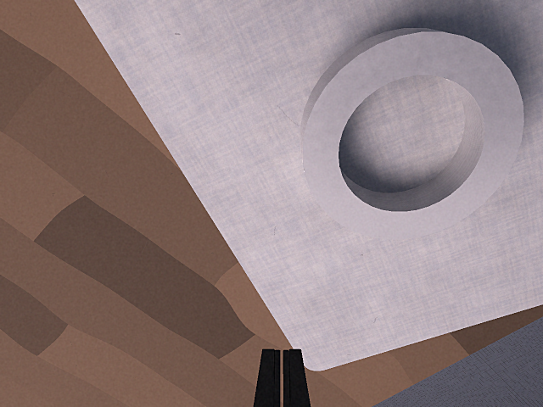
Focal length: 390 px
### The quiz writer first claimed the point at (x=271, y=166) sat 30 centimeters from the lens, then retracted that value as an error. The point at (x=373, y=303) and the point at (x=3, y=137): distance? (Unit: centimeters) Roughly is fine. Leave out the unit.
27

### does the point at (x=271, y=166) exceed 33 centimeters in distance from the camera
nope

